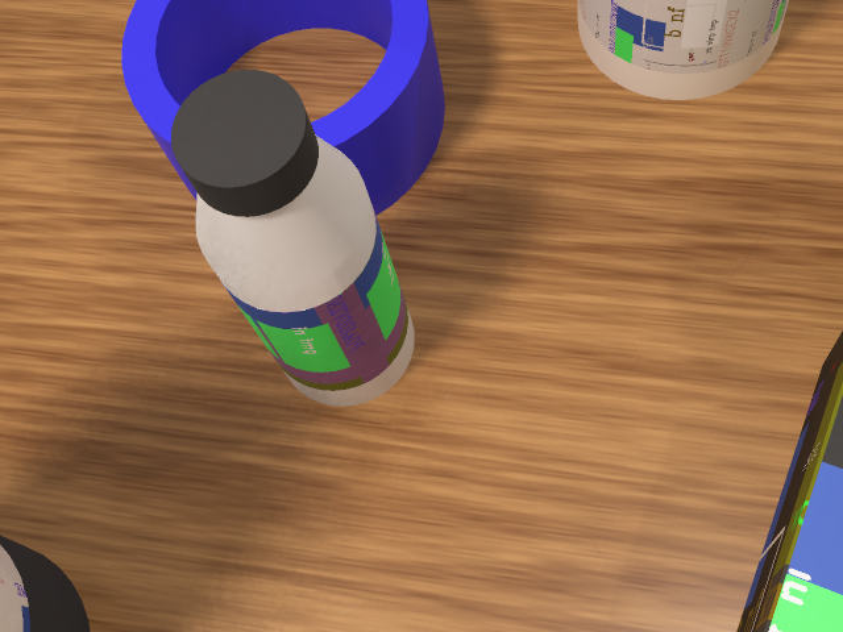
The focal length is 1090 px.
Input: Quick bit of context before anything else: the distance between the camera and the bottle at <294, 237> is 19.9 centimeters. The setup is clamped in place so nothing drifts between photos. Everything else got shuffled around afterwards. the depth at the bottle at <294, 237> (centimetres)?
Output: 19.9 cm, going by the figure you gave.
